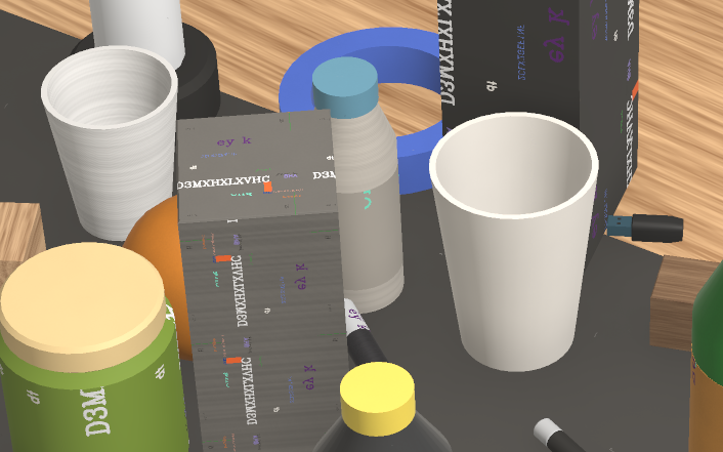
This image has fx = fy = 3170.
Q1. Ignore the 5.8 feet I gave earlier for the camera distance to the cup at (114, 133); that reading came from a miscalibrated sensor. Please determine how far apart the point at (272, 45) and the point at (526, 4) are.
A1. The distance is about 0.9 feet.

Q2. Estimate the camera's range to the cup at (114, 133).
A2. Somewhere near 5 feet.

